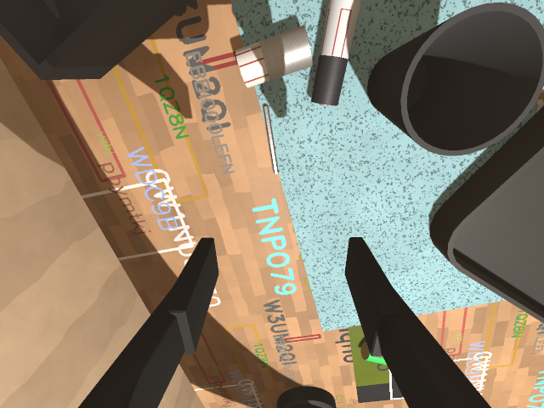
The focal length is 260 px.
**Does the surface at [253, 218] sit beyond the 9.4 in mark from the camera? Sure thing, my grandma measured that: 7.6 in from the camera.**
no

